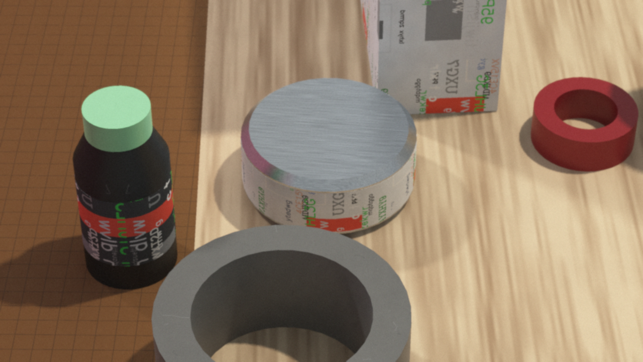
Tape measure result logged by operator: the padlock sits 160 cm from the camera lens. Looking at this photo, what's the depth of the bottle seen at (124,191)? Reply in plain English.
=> The camera sees the bottle seen at (124,191) at a depth of 74.4 cm.
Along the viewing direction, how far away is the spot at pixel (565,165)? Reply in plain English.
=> The spot at pixel (565,165) has a depth from the camera of 84.6 cm.
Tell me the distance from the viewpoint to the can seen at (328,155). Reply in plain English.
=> The distance between the lens and the can seen at (328,155) is 80.1 cm.
